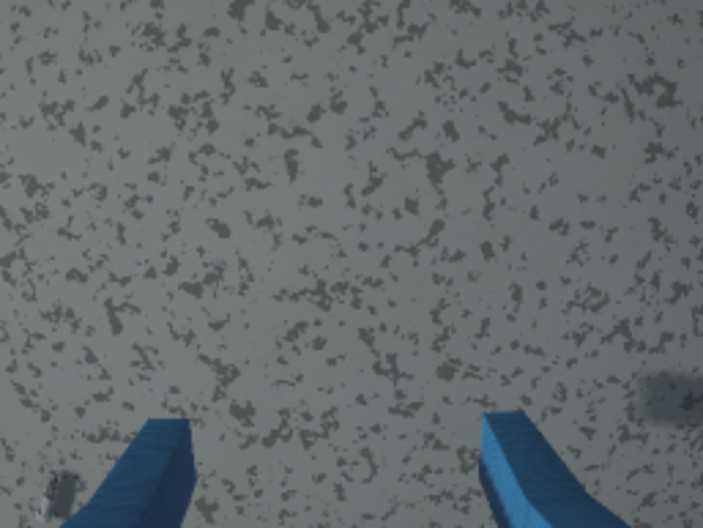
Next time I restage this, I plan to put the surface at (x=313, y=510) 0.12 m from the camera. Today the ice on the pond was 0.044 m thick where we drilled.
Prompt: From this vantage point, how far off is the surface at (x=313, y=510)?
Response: 0.182 m

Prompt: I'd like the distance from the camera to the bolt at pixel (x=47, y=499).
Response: 0.175 m

